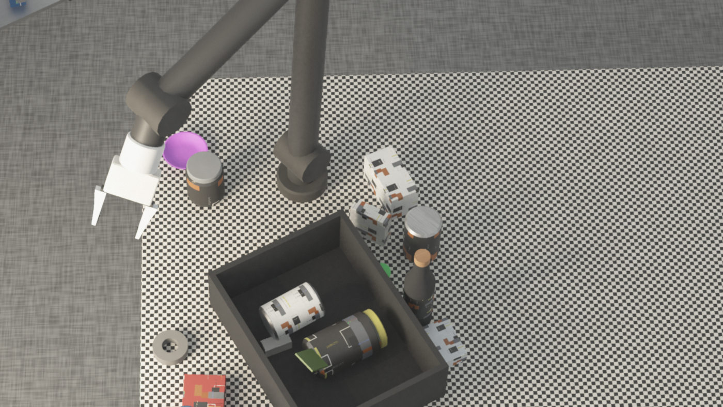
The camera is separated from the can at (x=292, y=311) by 3.72 m.
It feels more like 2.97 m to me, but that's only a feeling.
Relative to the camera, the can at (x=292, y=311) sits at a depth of 3.72 m.
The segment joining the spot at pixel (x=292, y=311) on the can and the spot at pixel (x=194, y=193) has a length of 0.36 m.
